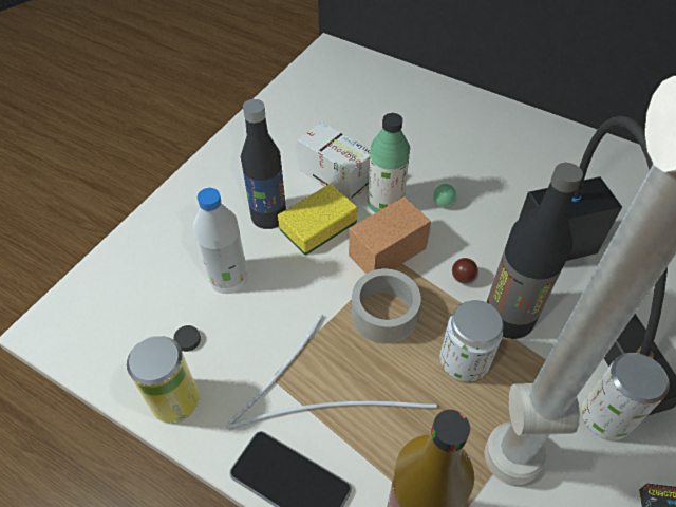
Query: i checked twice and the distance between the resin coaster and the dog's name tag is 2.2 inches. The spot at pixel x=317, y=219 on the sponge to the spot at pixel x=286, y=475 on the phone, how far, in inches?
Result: The distance from the spot at pixel x=317, y=219 on the sponge to the spot at pixel x=286, y=475 on the phone is 15.5 inches.
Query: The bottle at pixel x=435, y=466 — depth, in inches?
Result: The distance from the camera to the bottle at pixel x=435, y=466 is 21.4 inches.
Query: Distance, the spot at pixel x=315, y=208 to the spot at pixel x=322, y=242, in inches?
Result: The spot at pixel x=315, y=208 and the spot at pixel x=322, y=242 are 2.2 inches apart.
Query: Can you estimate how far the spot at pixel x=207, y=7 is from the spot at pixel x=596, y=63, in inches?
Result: In the real scene, the spot at pixel x=596, y=63 and the spot at pixel x=207, y=7 are separated by 80.1 inches, point to point.
